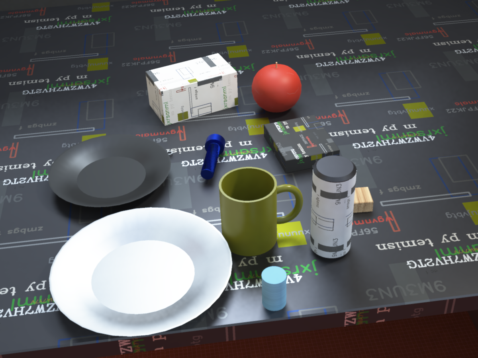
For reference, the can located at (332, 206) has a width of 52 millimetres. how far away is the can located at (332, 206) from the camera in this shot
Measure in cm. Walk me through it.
Physical size ≈ 5.2 cm (from the question)
Endpoints: (311, 206), (353, 208)
Size in the image = √((353 - 311)² + (208 - 206)²) = 42 px
Focal length ≈ 720 px
Distance from the camera = focal length · physical size / size in the image = 720 · 5.2 / 42 = 89.1 cm
